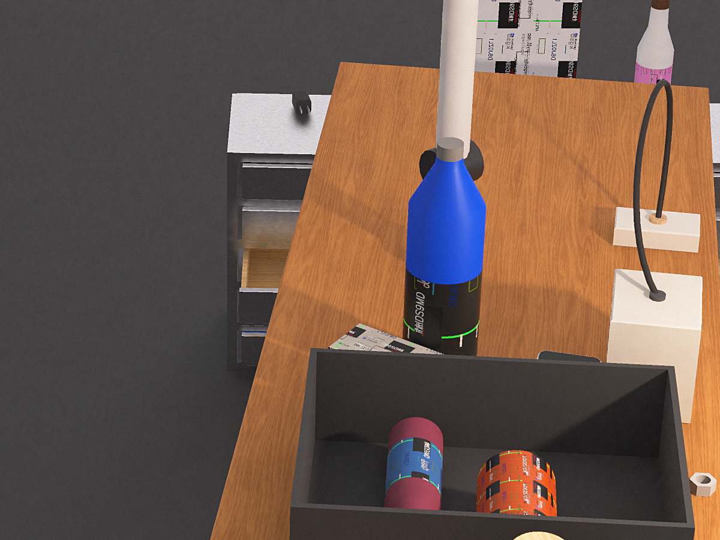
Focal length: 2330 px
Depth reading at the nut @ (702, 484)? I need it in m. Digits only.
2.54
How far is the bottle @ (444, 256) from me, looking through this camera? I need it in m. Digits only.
2.61
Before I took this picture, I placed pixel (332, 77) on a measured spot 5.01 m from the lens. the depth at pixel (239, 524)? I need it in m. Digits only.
2.48
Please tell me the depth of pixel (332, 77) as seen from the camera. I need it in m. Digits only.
5.01
